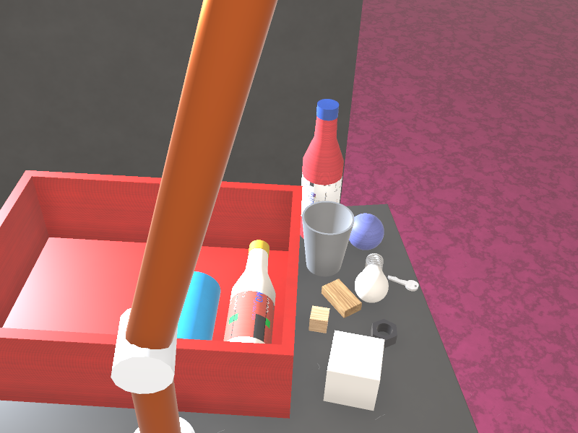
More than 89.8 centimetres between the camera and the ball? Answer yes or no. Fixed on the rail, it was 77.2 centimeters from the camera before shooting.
No.

